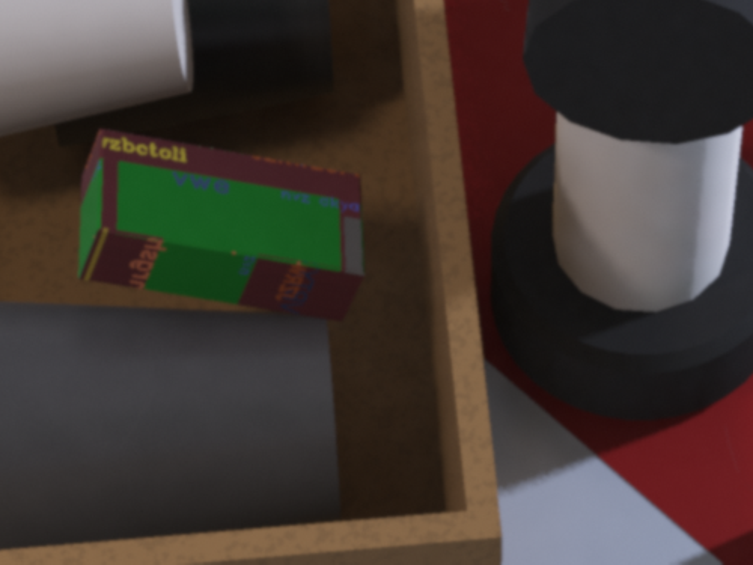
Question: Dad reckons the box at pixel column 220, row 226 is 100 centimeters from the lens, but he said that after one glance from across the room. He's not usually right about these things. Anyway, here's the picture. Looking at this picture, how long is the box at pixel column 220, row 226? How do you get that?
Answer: Distance from the camera ≈ 97.3 cm
Endpoints: (82, 202), (361, 249)
Size in pixels = sqrt((361 - 82)^2 + (249 - 202)^2) = 283 px
Focal length ≈ 3470 px
Physical size = distance from the camera * size in pixels / focal length = 97.3 * 283 / 3470 = 7.9 cm
